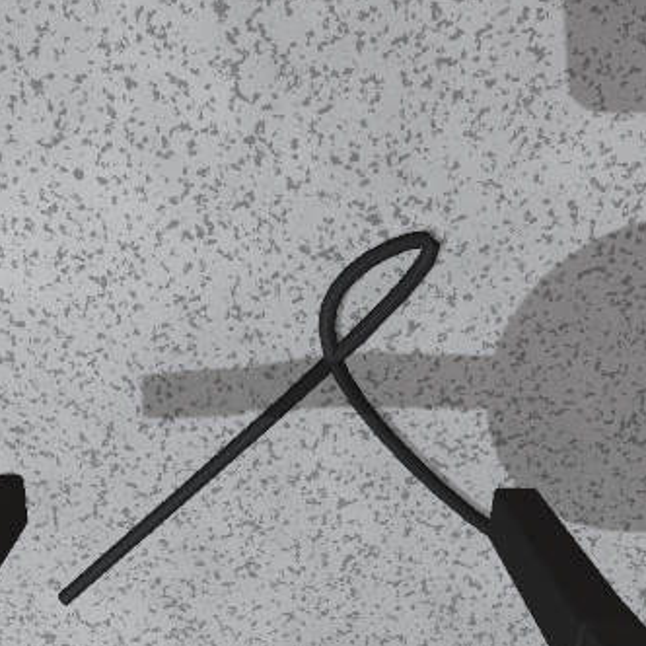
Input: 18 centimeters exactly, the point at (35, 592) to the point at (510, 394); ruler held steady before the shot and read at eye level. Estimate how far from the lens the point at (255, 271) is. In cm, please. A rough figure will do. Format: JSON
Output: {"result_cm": 18}
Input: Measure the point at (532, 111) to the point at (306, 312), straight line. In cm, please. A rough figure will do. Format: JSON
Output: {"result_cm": 9}
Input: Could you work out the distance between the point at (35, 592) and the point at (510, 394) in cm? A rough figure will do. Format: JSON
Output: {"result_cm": 18}
